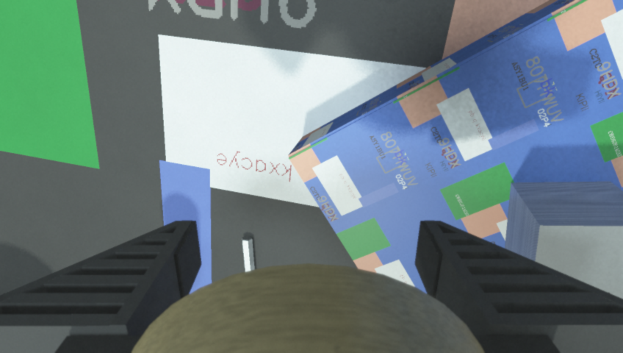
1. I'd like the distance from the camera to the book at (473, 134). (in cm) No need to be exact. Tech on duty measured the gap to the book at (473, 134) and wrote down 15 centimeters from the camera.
15 centimeters
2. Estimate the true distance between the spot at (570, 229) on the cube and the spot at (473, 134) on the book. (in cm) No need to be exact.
approximately 5 centimeters
